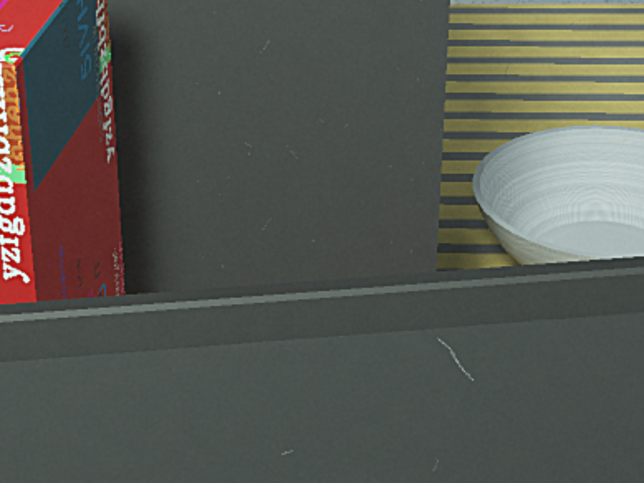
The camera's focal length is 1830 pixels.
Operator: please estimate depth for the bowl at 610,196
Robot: 801 mm.
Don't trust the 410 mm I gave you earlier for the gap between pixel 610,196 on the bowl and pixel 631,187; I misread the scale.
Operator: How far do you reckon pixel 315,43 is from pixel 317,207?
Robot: 59 mm.
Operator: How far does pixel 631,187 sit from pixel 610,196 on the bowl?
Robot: 10 mm.
